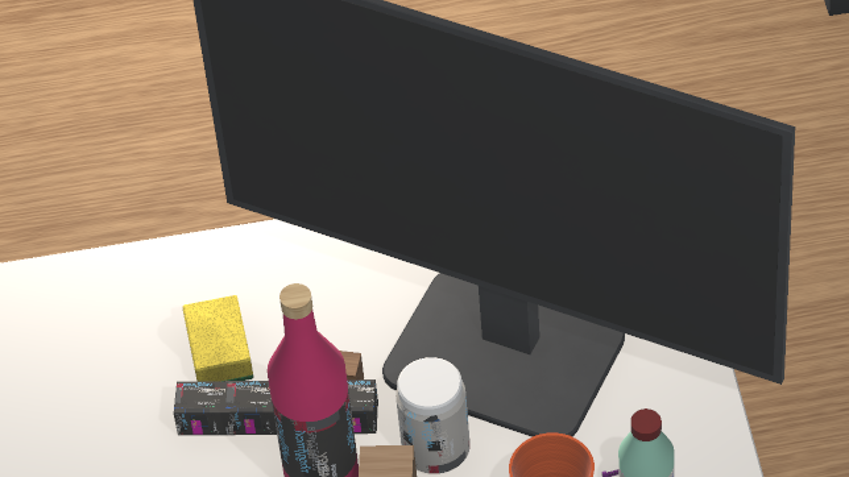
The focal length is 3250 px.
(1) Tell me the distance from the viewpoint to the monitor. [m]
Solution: 3.19 m
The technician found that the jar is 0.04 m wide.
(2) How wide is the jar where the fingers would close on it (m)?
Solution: 0.04 m
